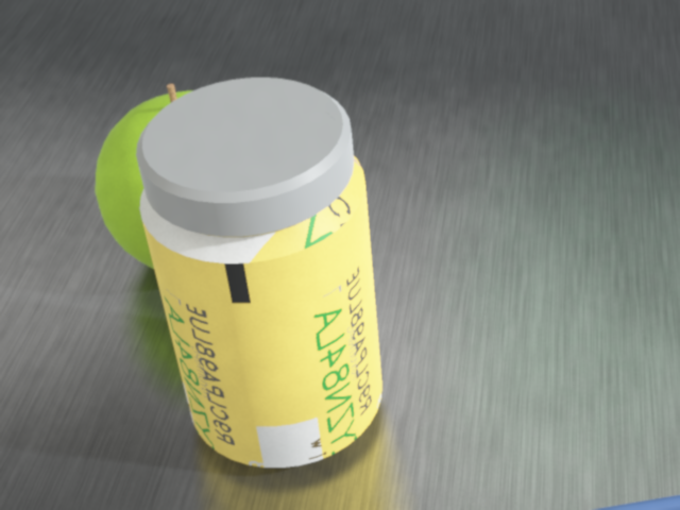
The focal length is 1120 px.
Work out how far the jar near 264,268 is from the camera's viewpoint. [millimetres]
around 294mm
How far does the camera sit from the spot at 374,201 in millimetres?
around 455mm
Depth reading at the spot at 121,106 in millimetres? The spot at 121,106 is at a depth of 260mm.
260mm
